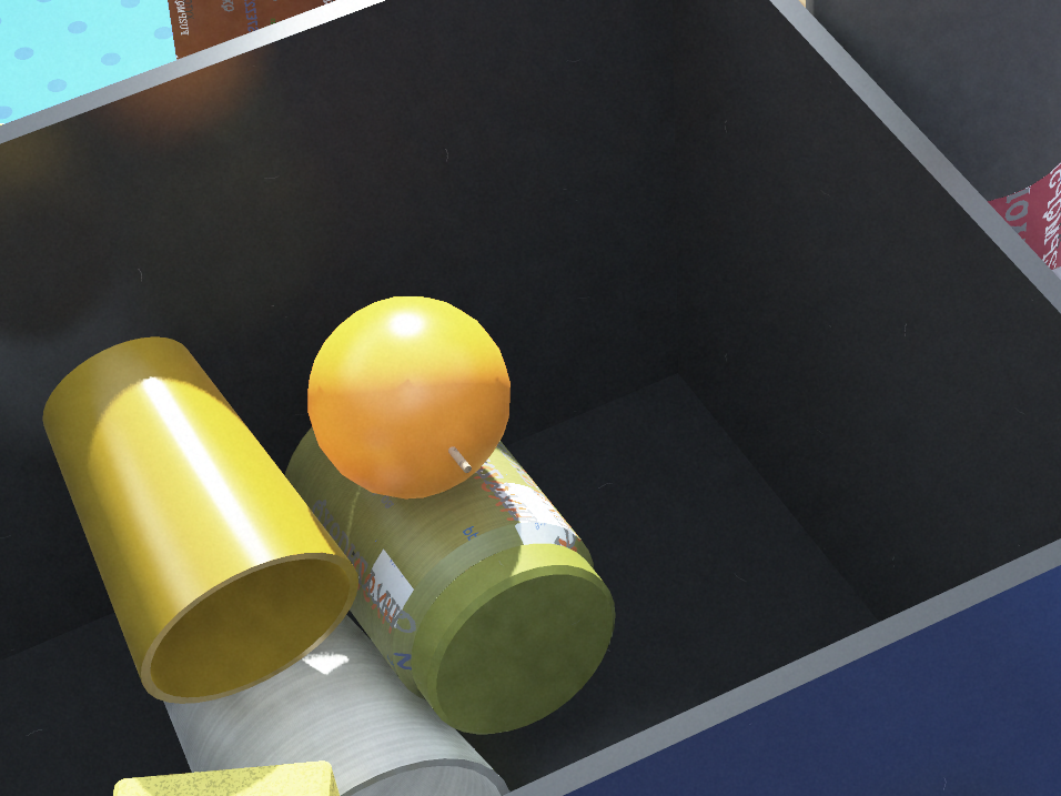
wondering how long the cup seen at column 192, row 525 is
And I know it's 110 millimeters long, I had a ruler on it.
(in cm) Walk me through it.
True size = 11.0 cm (from the question)
No estimate is needed, so the answer is 11.0 cm.
